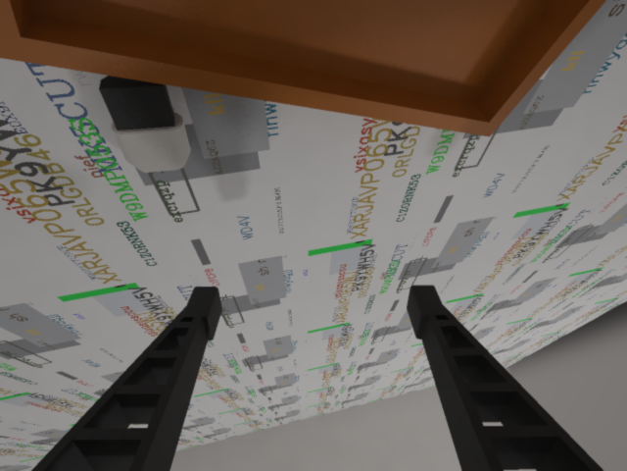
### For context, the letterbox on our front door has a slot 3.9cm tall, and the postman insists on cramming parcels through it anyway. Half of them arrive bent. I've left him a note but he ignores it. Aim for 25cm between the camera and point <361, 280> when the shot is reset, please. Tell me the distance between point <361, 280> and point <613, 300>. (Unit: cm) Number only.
52.1

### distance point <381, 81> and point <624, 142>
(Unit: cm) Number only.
17.6

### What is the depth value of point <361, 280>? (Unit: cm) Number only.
28.3

